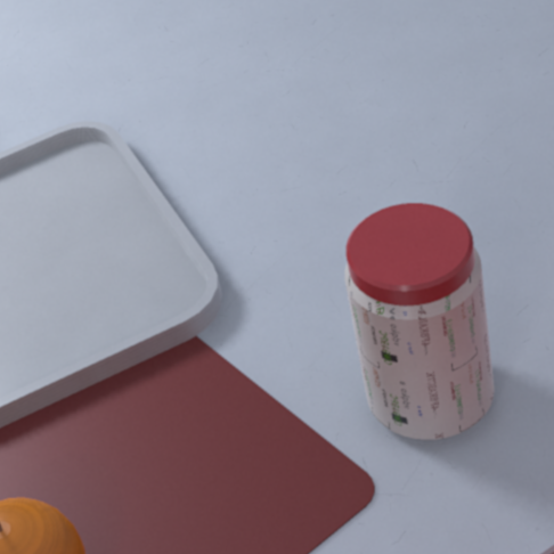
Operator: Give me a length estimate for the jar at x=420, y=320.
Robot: 13.3 cm
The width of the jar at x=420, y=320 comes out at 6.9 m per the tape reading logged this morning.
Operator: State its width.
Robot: Roughly 6.9 cm. The 6.9 m figure must have the wrong number or unit.
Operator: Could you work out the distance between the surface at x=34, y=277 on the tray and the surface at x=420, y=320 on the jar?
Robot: 31.7 cm
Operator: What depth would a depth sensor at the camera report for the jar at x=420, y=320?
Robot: 74.9 cm
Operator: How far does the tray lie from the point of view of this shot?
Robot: 98.6 cm
